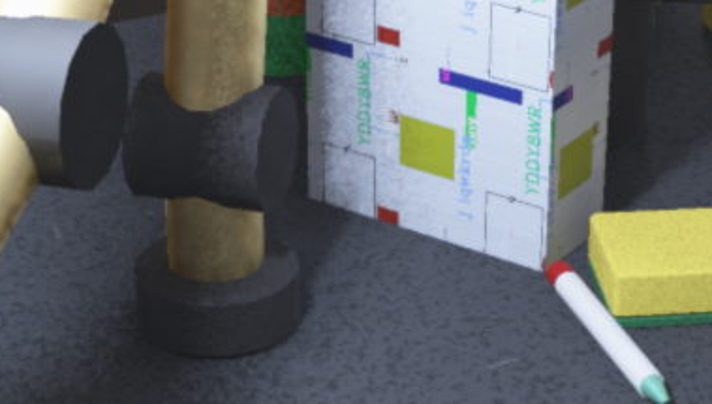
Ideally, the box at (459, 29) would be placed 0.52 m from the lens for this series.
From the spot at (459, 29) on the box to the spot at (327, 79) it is 0.09 m.
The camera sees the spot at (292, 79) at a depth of 1.3 m.
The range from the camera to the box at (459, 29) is 1.04 m.
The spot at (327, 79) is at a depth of 1.11 m.
